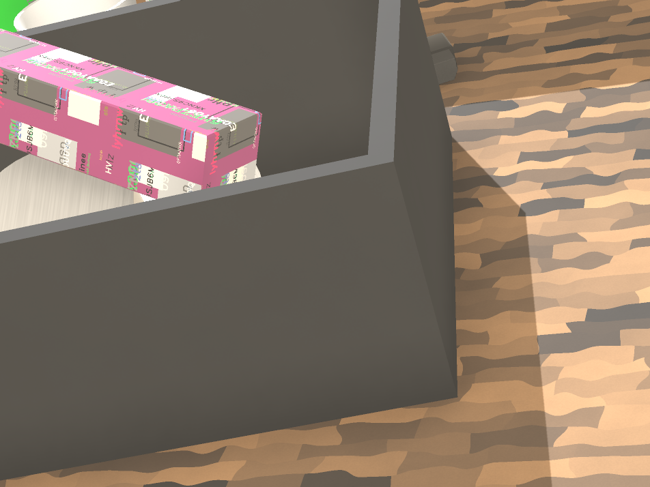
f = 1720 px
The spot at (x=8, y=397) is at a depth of 77.2 cm.
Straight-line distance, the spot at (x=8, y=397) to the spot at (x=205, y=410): 8.9 cm.
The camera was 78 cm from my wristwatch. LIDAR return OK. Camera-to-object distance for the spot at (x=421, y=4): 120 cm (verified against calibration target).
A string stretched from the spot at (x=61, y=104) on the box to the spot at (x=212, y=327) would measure 13.3 cm.
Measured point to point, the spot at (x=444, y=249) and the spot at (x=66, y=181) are 18.7 cm apart.
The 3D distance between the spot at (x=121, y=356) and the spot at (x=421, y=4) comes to 50.2 cm.
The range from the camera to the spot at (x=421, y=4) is 120 cm.
